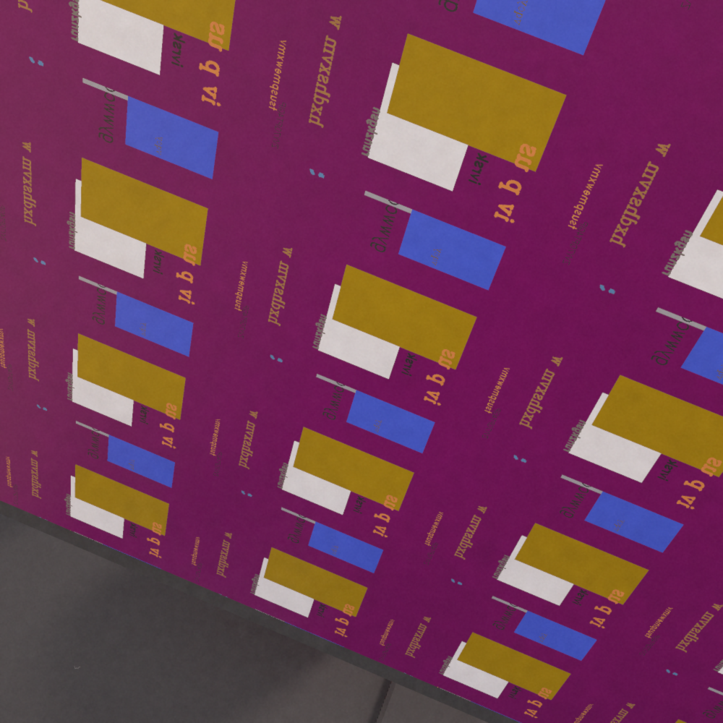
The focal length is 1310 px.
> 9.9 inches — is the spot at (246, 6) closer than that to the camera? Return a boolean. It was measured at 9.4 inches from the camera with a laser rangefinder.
True
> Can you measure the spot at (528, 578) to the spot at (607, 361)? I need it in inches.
3.5 inches
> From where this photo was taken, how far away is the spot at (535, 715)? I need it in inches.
15.6 inches
